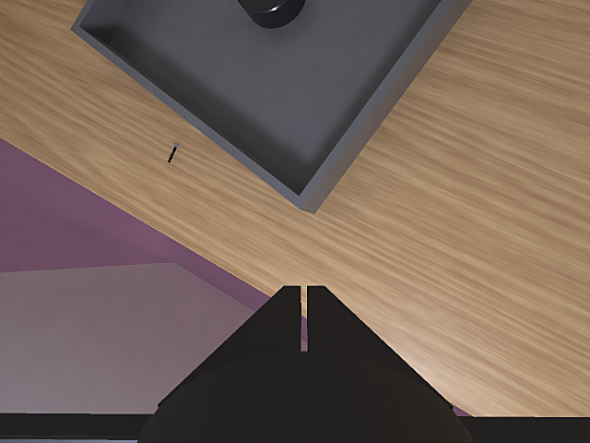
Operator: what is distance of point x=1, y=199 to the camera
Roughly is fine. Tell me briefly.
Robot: Somewhere near 58 inches.
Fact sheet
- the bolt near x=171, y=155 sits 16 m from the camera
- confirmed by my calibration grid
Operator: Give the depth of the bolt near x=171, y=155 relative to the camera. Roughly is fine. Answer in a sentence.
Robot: Roughly 16 inches. The 16 m figure must have the wrong number or unit.
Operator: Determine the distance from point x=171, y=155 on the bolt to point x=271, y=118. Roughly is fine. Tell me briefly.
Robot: Estimated: 4 inches.
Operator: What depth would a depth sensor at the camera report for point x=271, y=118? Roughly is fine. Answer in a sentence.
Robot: The camera is 15 inches from point x=271, y=118.
